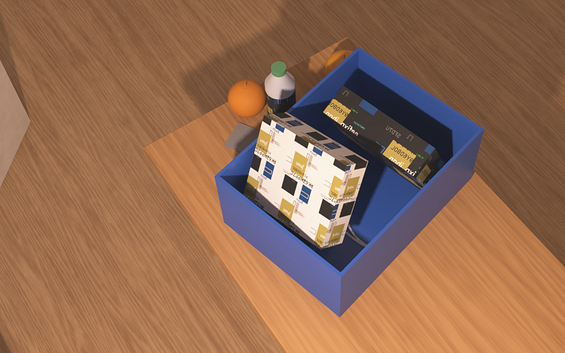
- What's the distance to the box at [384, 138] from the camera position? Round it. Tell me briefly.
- About 1.6 metres from the camera.
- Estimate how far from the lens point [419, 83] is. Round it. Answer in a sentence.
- It's about 2.7 metres away.
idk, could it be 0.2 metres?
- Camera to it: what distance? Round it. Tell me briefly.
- Somewhere near 2.7 metres.
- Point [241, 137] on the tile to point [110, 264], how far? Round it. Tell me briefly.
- approx 0.8 metres
